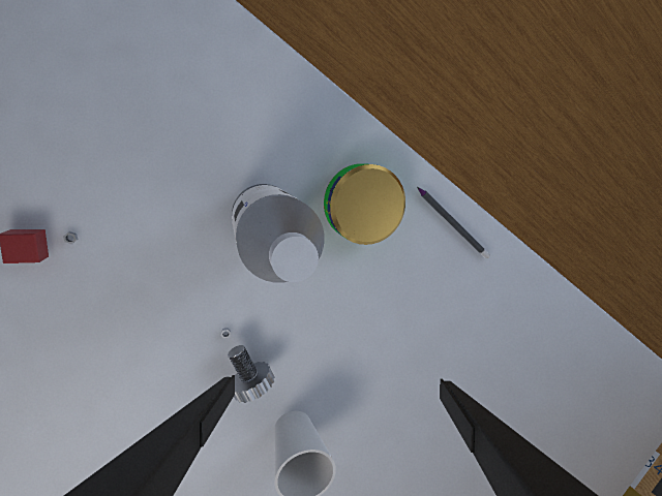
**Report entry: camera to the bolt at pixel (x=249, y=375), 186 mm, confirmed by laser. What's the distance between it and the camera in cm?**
18.6 centimeters.

